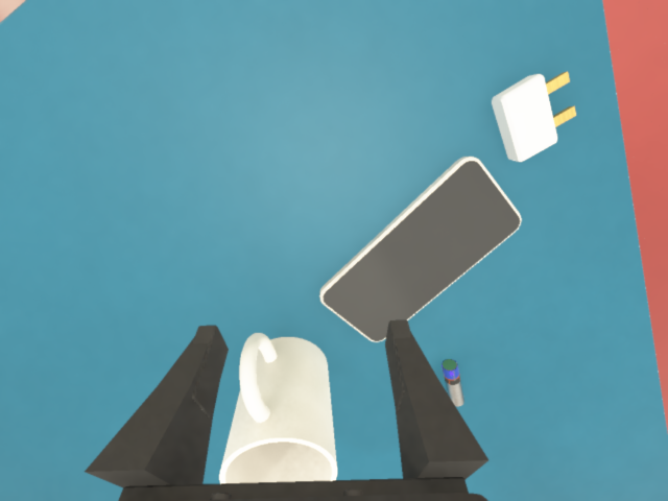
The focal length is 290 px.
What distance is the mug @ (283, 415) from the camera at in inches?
7.3 inches
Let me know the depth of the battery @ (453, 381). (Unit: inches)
10.7 inches
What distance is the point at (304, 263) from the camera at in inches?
8.9 inches
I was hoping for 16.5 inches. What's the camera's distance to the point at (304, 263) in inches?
8.9 inches
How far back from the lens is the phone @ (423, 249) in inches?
8.7 inches
